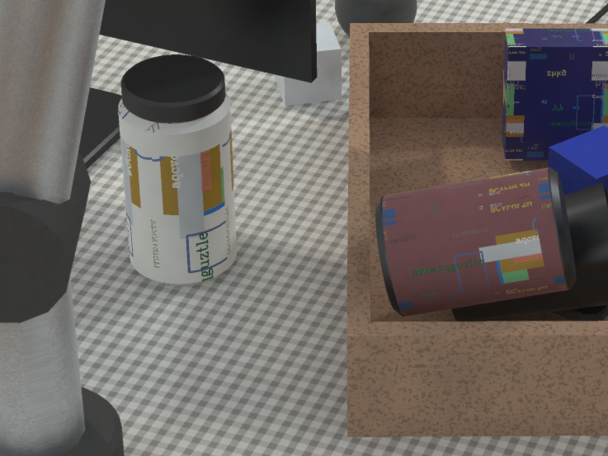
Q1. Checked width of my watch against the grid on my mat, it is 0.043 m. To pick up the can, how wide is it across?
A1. approx. 0.07 m

